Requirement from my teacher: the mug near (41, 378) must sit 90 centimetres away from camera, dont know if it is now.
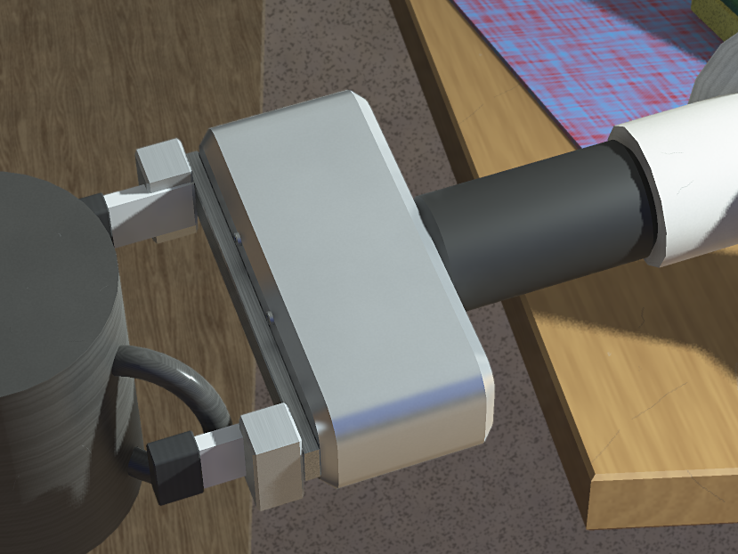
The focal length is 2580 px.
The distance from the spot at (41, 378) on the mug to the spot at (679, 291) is 44 centimetres.
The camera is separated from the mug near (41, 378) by 78 centimetres.
